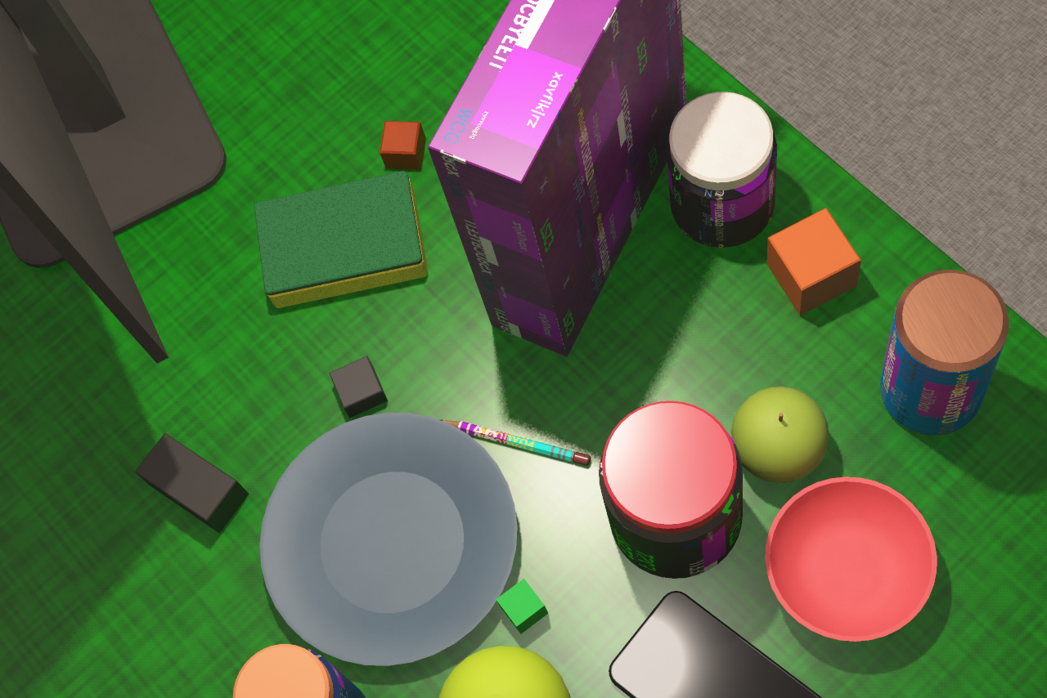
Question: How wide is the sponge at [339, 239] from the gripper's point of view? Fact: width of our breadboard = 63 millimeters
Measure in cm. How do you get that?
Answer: Distance from the camera ≈ 116.6 cm
Edges: (328, 187), (350, 292)
Size in pixels = √((350 - 328)² + (292 - 187)²) = 107 px
Focal length ≈ 1660 px
Real size = distance from the camera × size in pixels / focal length = 116.6 × 107 / 1660 = 7.5 cm
